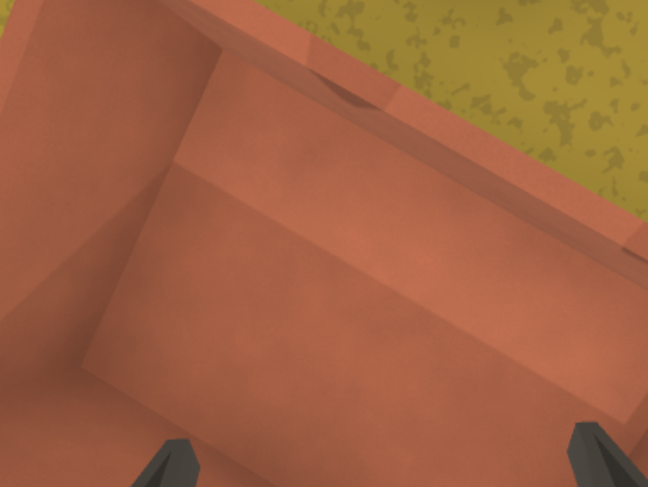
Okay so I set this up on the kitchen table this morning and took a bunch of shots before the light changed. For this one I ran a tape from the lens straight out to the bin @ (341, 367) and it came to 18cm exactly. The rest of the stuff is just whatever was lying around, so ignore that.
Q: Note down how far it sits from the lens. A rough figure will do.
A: 18cm
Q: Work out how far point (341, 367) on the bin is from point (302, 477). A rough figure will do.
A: 4cm
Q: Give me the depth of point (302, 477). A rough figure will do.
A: 18cm
